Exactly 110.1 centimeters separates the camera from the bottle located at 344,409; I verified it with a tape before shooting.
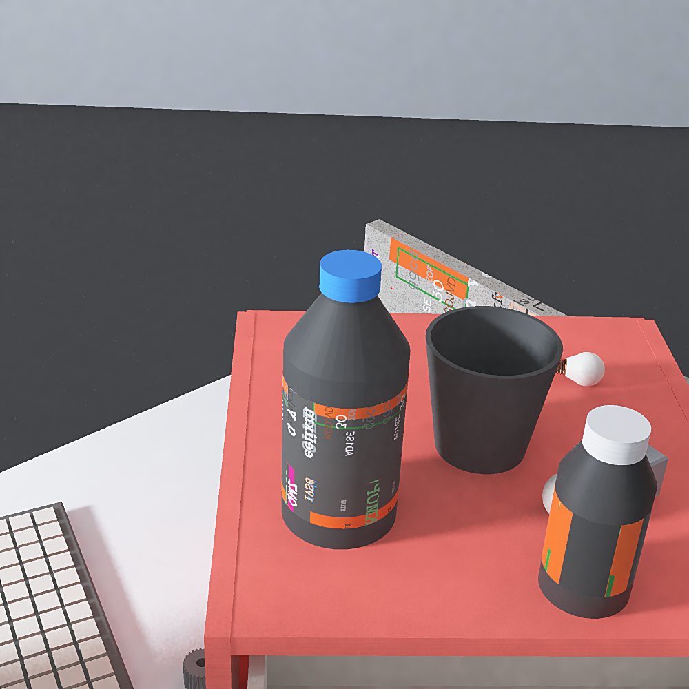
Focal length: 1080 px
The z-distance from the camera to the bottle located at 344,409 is 110.1 centimeters.
